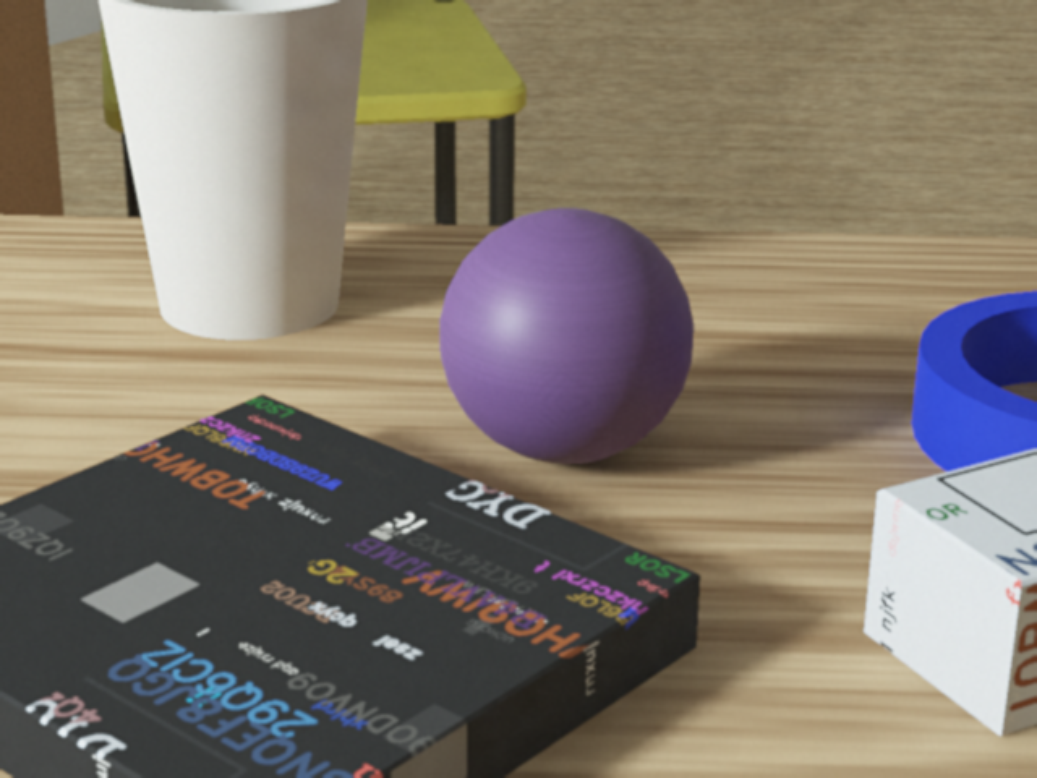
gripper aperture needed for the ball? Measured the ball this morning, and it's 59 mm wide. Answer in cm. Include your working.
Actual size = 5.9 cm, as given
So the width is 5.9 cm.
